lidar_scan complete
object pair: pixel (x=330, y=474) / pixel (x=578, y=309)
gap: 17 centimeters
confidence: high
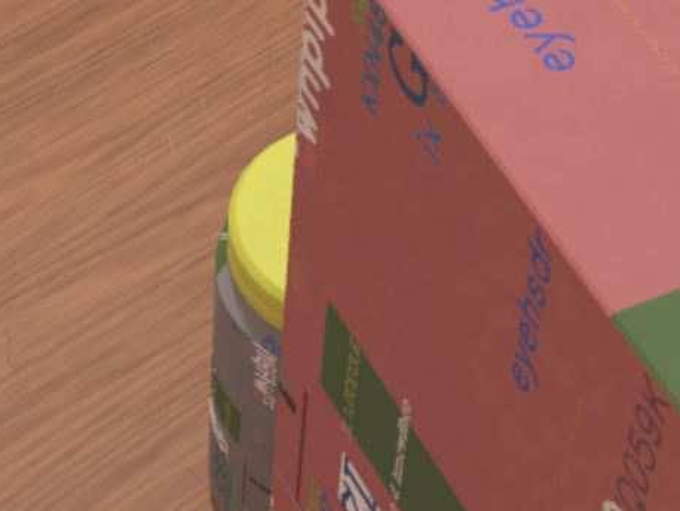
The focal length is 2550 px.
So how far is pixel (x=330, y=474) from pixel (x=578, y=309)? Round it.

17 centimeters

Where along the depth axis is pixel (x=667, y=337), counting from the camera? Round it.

45 centimeters

